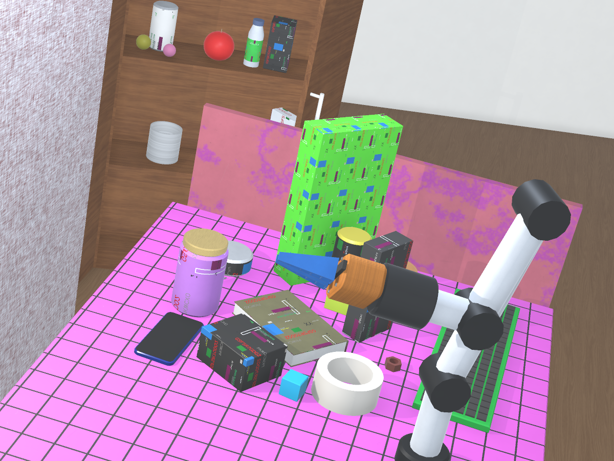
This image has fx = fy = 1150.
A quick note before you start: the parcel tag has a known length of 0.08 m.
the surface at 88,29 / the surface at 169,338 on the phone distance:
0.64 m.
